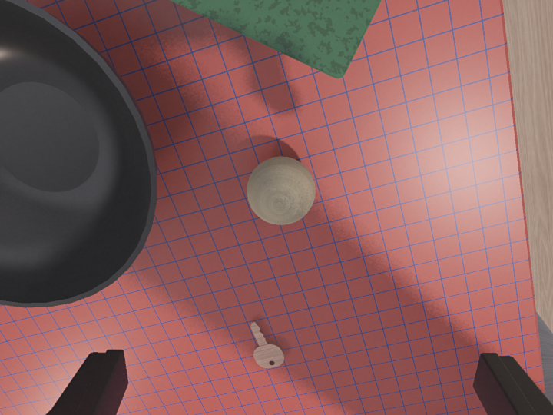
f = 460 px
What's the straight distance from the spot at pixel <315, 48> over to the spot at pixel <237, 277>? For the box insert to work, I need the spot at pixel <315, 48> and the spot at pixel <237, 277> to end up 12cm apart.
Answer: Approximately 15.4cm.
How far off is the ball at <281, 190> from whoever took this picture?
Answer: Approximately 22.8cm.
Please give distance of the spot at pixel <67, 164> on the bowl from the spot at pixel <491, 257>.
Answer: Approximately 25.6cm.
